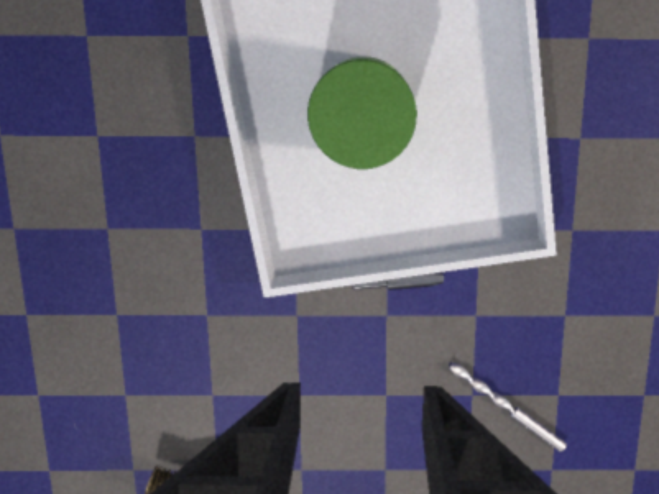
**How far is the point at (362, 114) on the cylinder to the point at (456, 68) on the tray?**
Between the point at (362, 114) on the cylinder and the point at (456, 68) on the tray, the distance is 6.3 centimeters.

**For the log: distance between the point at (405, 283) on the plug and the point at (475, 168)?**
In the real scene, the point at (405, 283) on the plug and the point at (475, 168) are separated by 6.8 centimeters, point to point.

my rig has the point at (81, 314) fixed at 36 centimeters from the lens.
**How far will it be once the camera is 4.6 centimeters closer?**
Going by the figure you gave, it's 31.4 centimeters.

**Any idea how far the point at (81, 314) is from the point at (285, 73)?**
The straight-line distance between the point at (81, 314) and the point at (285, 73) is 16.6 centimeters.

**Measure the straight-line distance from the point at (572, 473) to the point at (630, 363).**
The Euclidean distance from the point at (572, 473) to the point at (630, 363) measures 7.3 centimeters.

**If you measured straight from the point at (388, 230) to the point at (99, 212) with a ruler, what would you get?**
In the real scene, the point at (388, 230) and the point at (99, 212) are separated by 14.5 centimeters, point to point.

